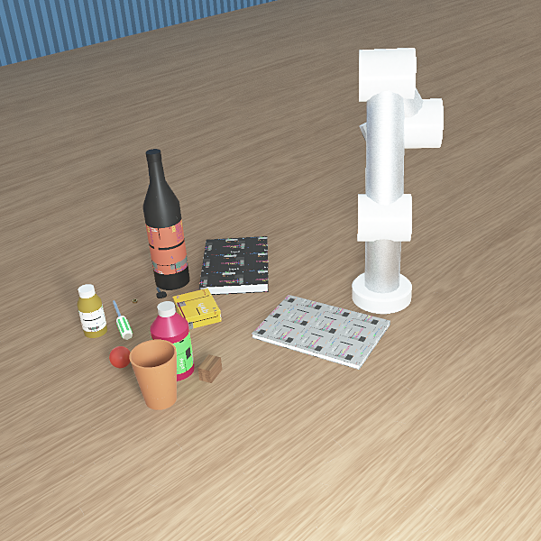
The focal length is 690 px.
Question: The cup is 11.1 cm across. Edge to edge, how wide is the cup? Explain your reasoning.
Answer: Actual span ≈ 11.1 cm (your figure)
Answer: 11.1 cm
